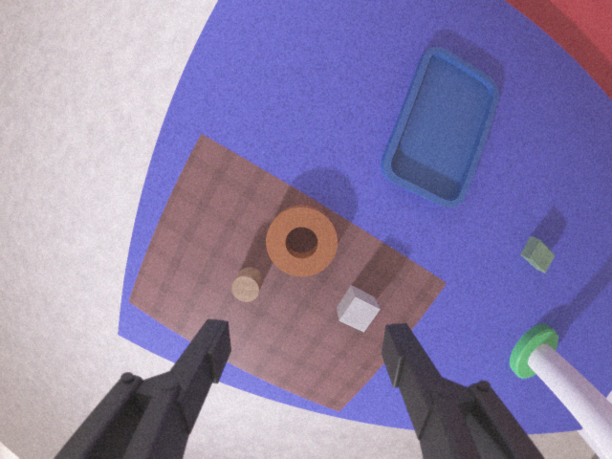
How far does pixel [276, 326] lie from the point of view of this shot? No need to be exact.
Close to 0.33 m.
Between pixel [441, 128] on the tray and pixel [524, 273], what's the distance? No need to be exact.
Close to 0.22 m.
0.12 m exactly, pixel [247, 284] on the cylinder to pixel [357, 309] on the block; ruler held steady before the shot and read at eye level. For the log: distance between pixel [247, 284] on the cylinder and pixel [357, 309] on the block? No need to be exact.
It comes to 0.12 m.
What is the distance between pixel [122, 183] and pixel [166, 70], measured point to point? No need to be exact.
It comes to 0.5 m.
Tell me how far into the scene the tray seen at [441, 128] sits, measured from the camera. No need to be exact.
It's 0.3 m away.
